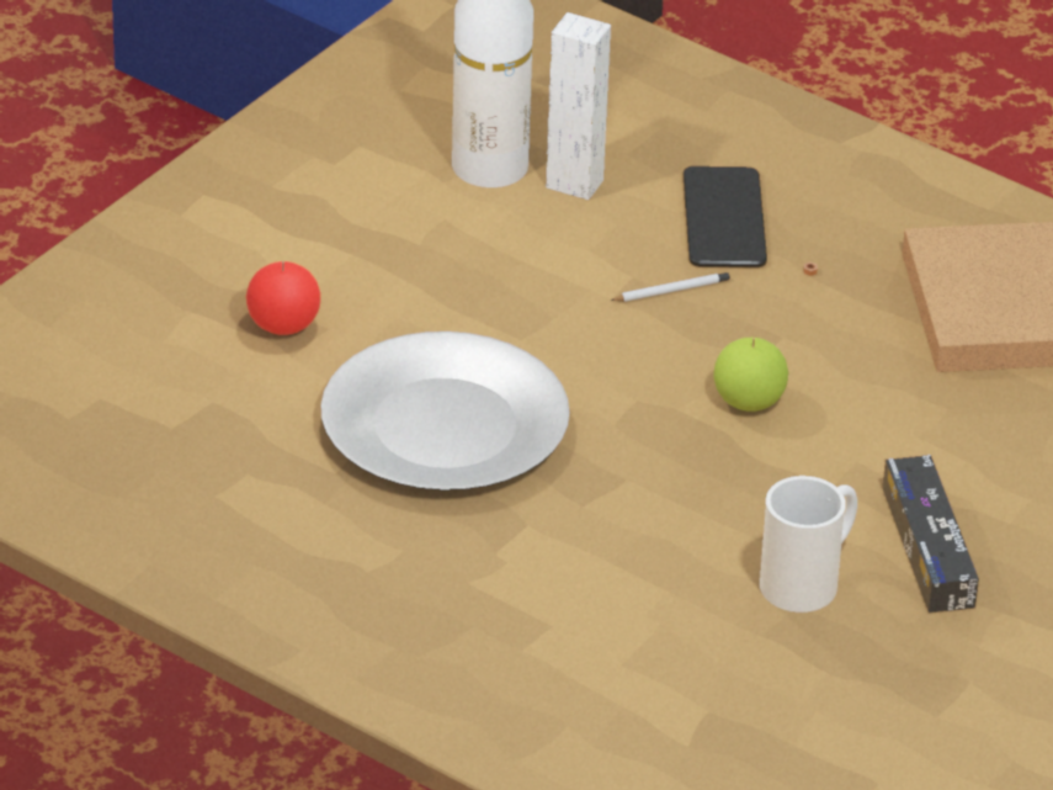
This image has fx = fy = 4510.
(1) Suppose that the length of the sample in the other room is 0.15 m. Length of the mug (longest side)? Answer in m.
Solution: 0.12 m.
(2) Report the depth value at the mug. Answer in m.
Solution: 3.98 m.
